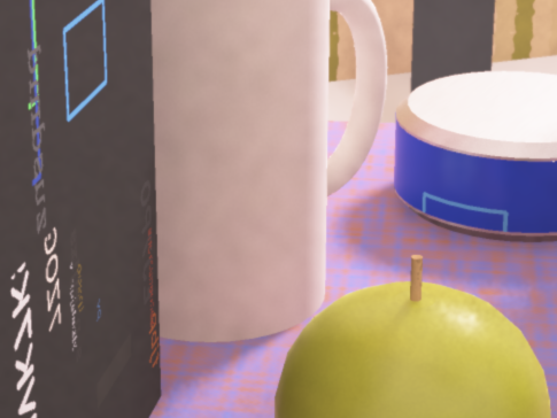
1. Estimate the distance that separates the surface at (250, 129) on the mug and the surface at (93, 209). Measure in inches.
3.6 in
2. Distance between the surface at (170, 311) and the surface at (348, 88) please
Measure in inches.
119.6 in
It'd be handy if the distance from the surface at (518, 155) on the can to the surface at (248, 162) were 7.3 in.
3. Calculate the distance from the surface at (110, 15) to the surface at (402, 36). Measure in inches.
127.1 in
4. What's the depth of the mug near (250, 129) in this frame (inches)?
16.9 in
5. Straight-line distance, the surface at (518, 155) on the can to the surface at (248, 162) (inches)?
4.4 in
